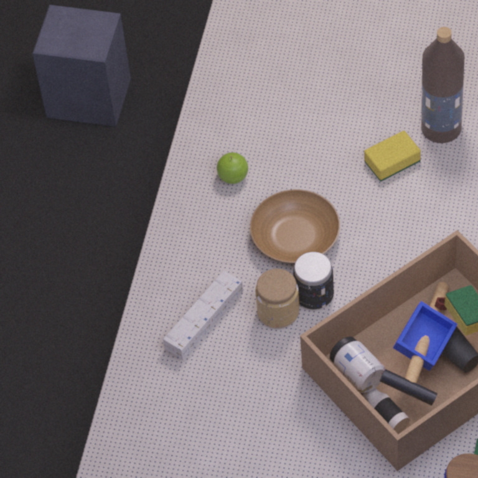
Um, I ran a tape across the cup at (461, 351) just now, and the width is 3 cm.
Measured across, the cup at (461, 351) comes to 3 cm.
